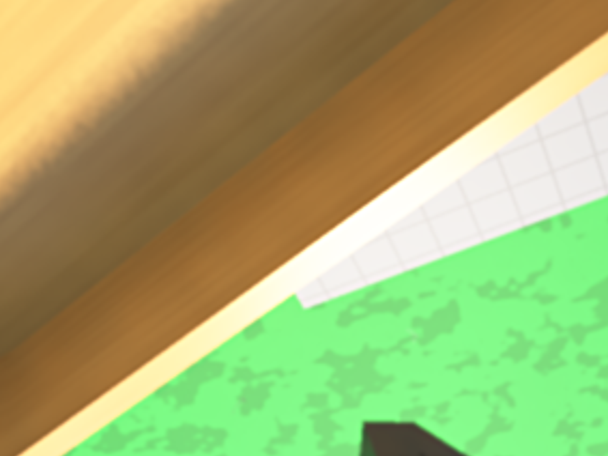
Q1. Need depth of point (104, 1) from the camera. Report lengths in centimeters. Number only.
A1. 19.6

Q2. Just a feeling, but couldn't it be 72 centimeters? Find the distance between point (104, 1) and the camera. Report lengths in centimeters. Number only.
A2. 19.6

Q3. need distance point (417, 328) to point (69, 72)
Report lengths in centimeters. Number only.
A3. 10.2

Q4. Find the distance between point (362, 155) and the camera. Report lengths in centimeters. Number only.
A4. 19.5

